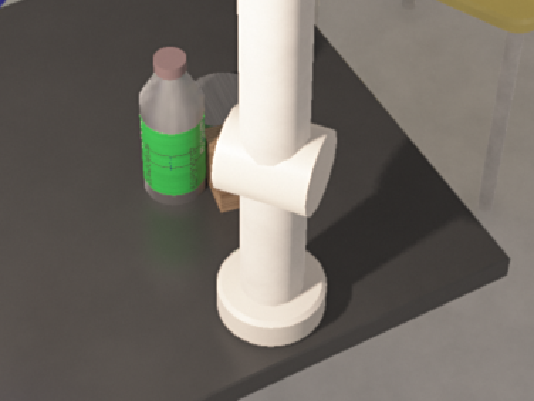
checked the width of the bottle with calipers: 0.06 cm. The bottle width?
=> About 0.06 m, going by the photo. Is 0.06 cm a typo?
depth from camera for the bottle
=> 1.4 m
